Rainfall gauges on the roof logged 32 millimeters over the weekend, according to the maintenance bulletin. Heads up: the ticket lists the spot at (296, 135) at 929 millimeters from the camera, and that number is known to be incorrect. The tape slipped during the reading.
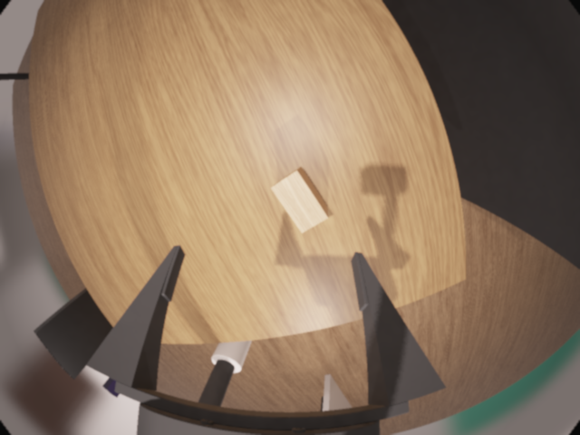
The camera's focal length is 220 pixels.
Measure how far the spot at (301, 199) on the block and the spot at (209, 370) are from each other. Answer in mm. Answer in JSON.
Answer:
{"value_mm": 2441}
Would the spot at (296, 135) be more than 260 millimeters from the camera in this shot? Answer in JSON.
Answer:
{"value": true}
